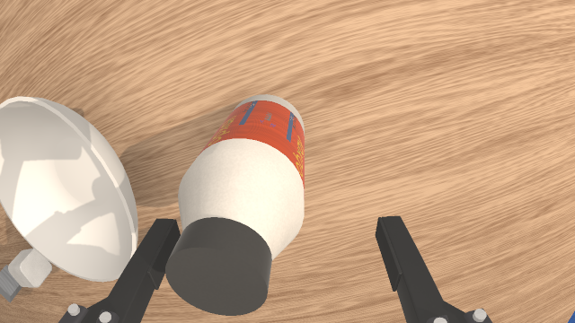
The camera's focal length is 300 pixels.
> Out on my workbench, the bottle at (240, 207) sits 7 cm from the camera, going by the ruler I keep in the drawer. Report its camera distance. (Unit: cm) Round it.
7
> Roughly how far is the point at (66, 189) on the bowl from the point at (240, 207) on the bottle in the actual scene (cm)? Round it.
18
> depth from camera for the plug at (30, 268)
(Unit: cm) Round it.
19
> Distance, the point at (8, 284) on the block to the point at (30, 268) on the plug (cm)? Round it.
12
